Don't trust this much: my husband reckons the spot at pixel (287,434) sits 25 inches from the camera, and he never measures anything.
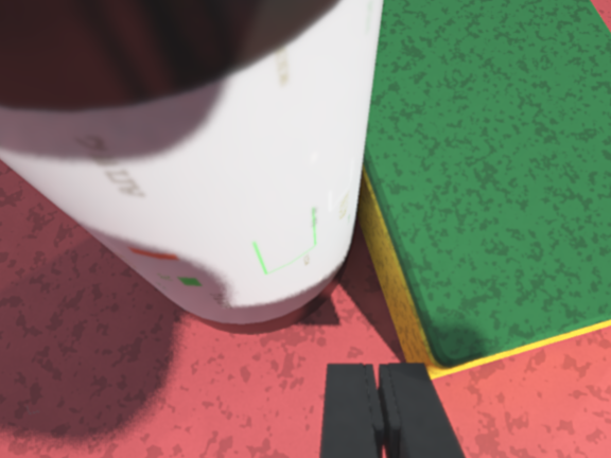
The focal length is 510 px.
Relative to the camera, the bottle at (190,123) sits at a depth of 1.7 inches.
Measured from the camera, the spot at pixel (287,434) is 4.7 inches away.
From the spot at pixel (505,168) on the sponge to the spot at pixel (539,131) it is 0.5 inches.
